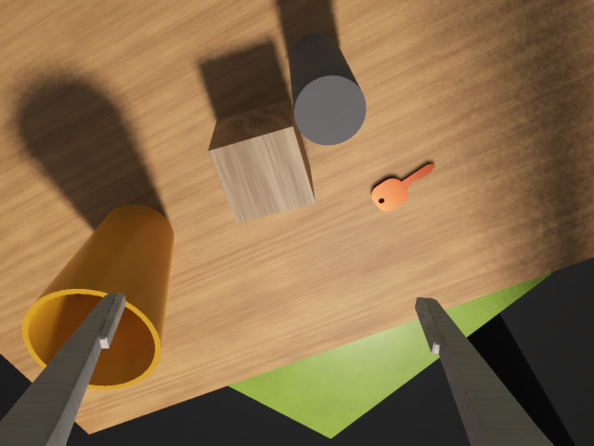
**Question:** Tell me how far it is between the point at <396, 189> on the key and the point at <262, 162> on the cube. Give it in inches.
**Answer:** 4.1 inches

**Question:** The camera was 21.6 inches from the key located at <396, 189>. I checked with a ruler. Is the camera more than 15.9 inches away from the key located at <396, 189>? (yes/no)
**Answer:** Yes

